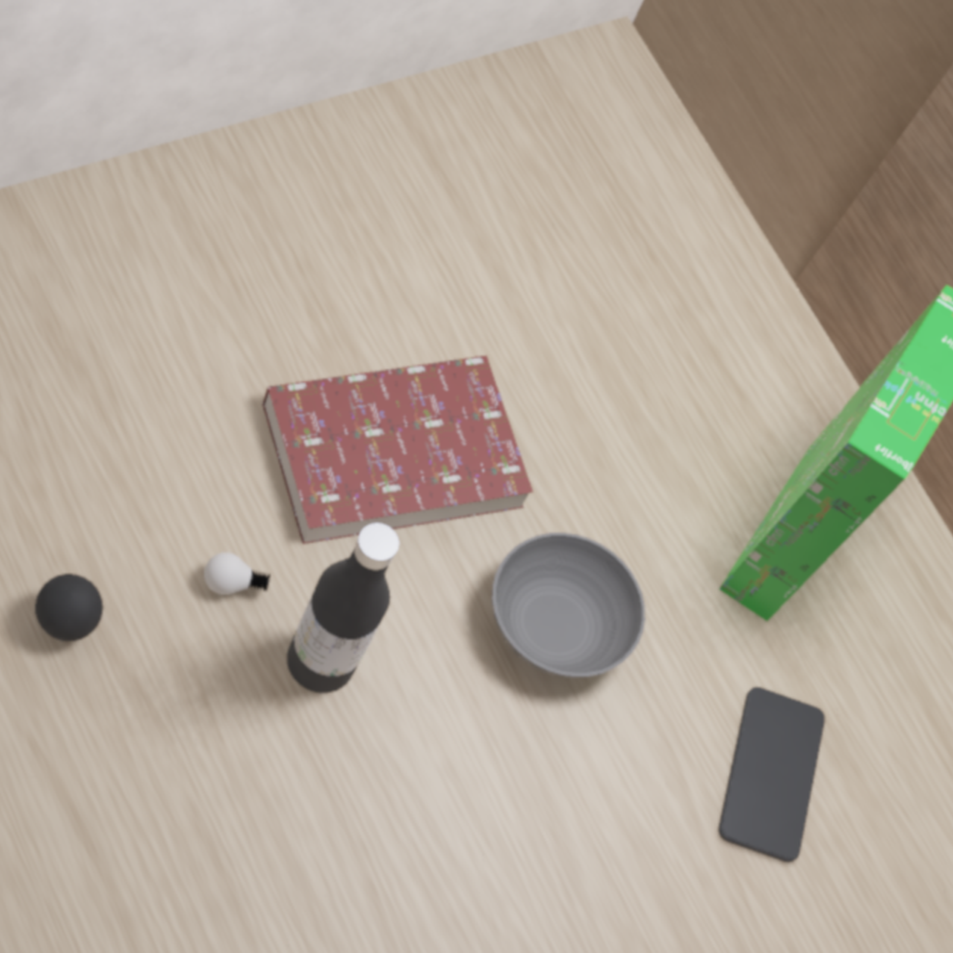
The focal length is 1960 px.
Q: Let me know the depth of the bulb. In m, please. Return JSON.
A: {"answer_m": 1.66}
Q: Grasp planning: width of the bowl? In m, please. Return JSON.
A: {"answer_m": 0.13}
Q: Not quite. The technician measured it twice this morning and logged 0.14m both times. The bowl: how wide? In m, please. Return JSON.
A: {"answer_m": 0.14}
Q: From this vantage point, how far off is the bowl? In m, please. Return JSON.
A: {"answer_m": 1.87}
